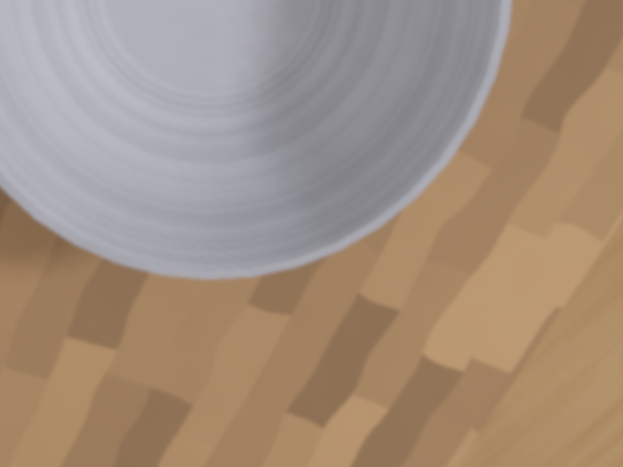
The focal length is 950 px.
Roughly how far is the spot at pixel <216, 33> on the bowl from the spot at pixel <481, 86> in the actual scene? ~8.8 cm.
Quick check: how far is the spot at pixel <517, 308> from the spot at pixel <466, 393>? ~4.2 cm.
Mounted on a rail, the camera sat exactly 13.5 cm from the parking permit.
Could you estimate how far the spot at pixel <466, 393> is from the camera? ~39.3 cm.
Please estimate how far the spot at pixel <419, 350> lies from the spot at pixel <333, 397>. ~3.9 cm.
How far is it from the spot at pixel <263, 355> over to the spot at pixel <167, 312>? ~4.2 cm.
